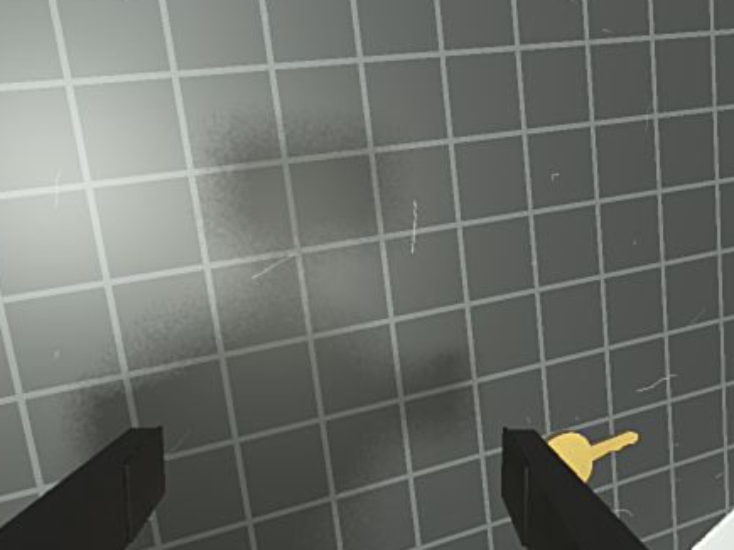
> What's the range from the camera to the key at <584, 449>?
I'd estimate 10 in.
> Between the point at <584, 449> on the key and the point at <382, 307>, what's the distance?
Around 4.3 in.
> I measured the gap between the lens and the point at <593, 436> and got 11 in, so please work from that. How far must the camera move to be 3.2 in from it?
It works out to 7.8 in.
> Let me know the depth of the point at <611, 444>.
The depth is 11 in.
